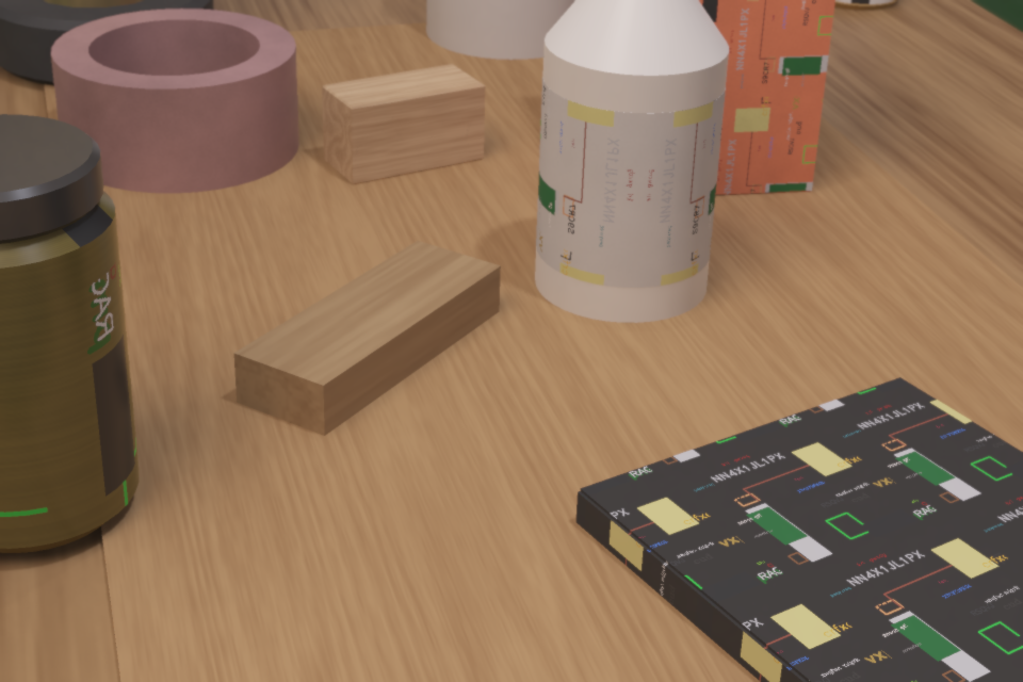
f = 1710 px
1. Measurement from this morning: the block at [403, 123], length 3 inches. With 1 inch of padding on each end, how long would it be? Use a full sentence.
It works out to 5 inches.
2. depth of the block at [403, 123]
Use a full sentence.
The camera sees the block at [403, 123] at a depth of 31 inches.
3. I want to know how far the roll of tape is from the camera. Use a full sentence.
The camera sees the roll of tape at a depth of 30 inches.
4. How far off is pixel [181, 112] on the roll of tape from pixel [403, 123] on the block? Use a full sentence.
The segment joining pixel [403, 123] on the block and pixel [181, 112] on the roll of tape has a length of 4 inches.
